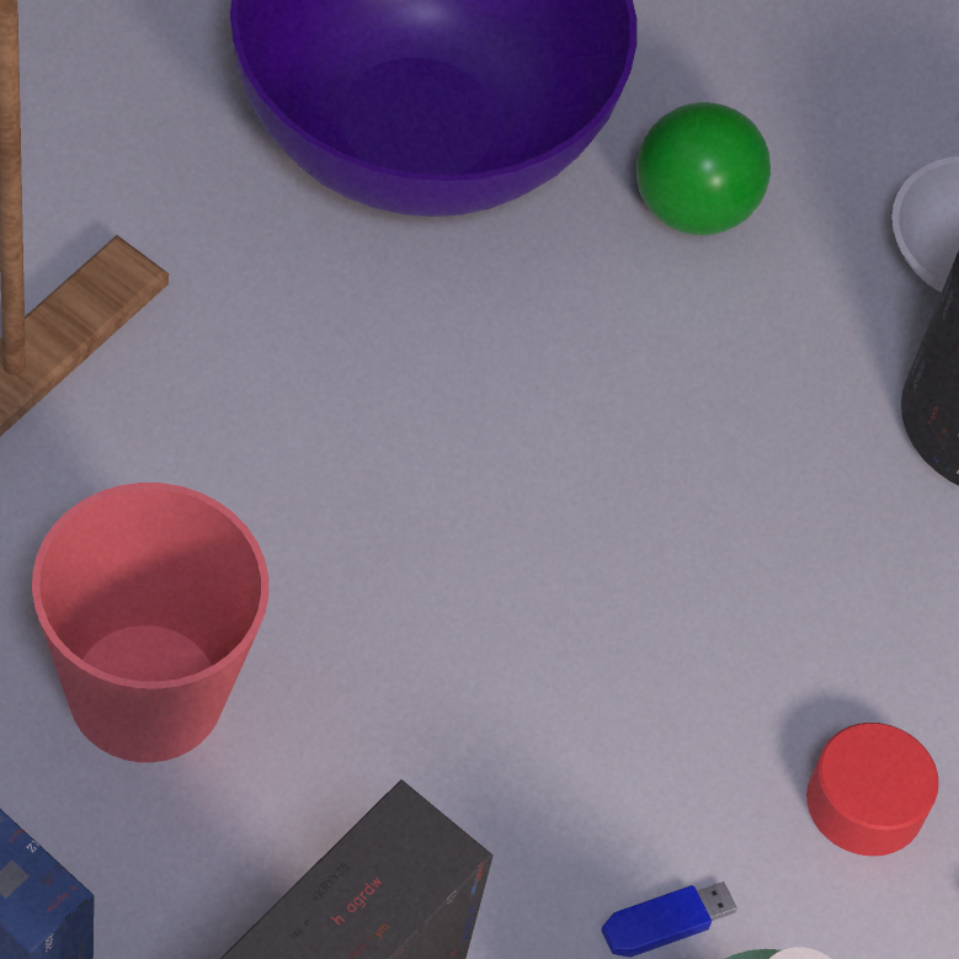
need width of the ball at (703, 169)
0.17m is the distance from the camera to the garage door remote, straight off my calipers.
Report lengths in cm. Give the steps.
Depth ≈ 136.5 cm
Edge pixels: (637, 168), (770, 168)
Span in the image = 770 - 637 = 133 px
Focal length ≈ 3230 px
Physical span = depth * span in the image / focal length = 136.5 * 133 / 3230 = 5.6 cm
